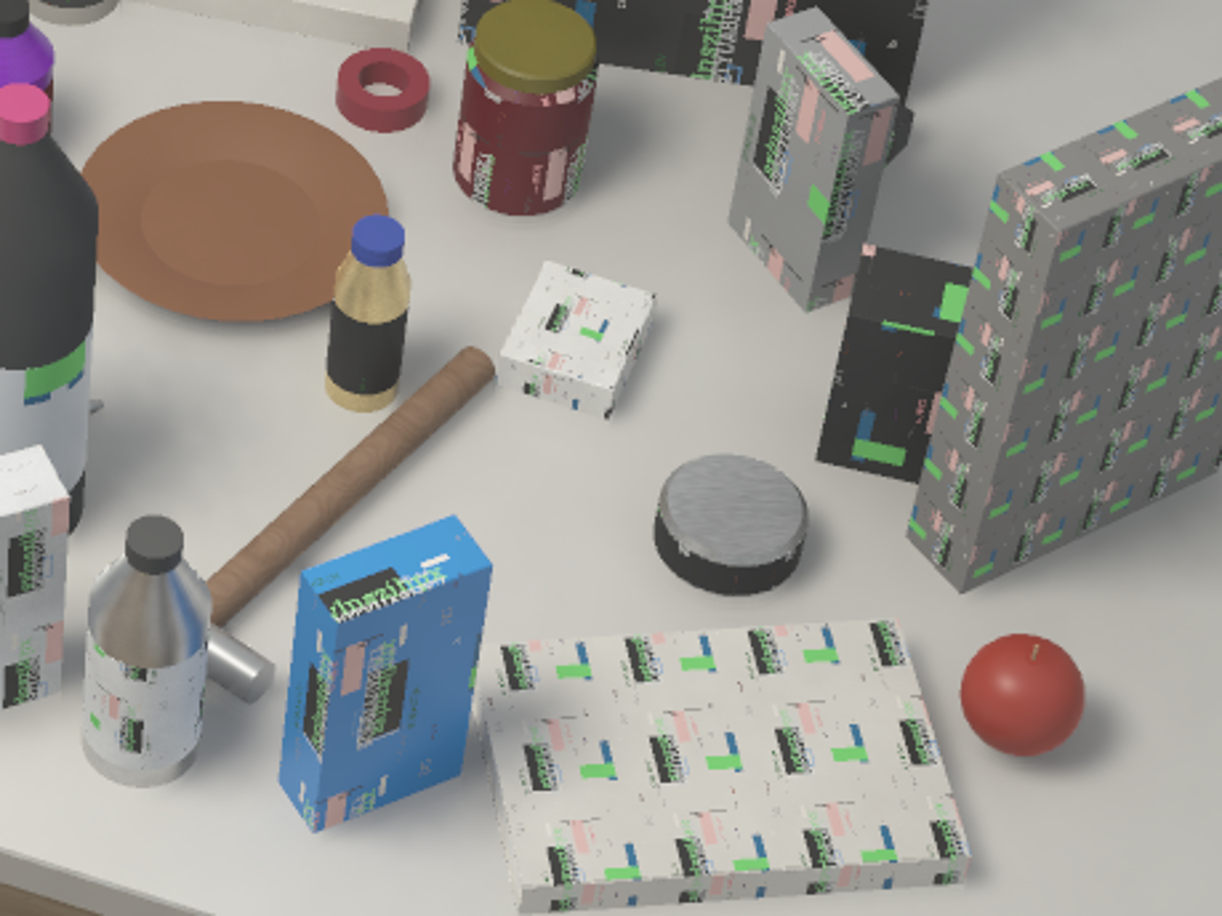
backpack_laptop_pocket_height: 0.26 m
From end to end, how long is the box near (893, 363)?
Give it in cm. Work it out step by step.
Depth ≈ 252.9 cm
Edge pixels: (868, 473), (918, 257)
Apparent span = √((918 − 868)² + (473 − 257)²) = 222 px
Focal length ≈ 4400 px
Real span = depth × apparent span / focal length = 252.9 × 222 / 4400 = 12.8 cm
